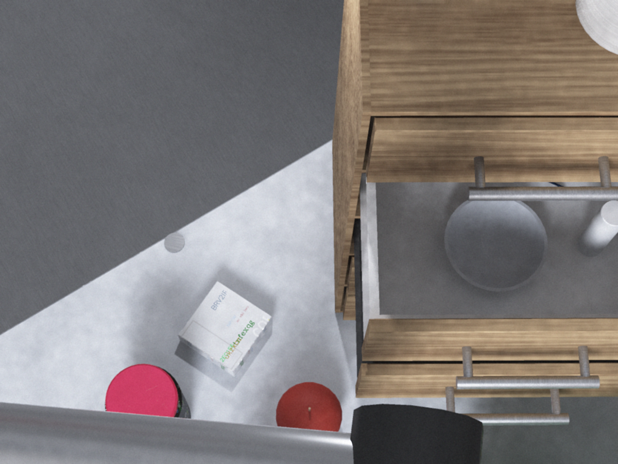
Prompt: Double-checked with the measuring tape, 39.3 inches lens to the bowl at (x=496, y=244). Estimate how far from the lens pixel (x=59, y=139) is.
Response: 84.8 inches

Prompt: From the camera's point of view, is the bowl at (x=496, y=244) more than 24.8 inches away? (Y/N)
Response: Y

